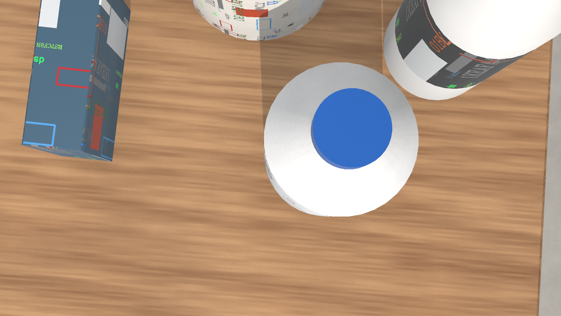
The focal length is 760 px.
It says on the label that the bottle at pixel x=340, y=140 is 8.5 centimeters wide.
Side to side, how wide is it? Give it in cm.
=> 8.5 centimeters
